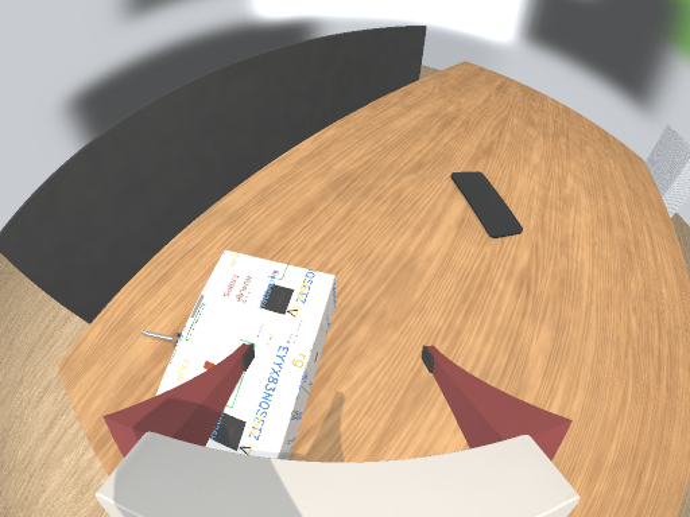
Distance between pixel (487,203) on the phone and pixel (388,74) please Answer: 103 centimeters
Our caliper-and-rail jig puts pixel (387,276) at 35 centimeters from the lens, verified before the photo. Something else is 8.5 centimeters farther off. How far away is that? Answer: 43.5 centimeters
